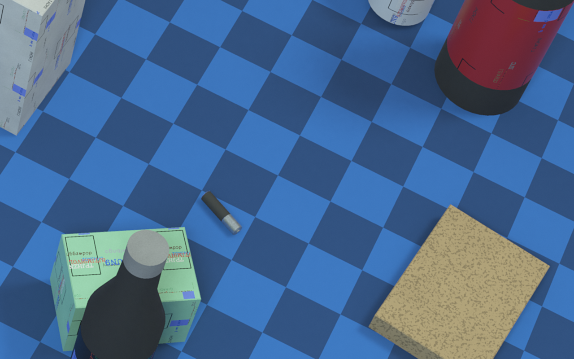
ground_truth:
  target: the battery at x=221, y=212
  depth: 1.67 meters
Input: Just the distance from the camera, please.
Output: That's 1.67 meters.
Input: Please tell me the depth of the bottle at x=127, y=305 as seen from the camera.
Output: 1.4 meters.
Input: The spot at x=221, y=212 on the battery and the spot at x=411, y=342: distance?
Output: I get 0.2 meters.
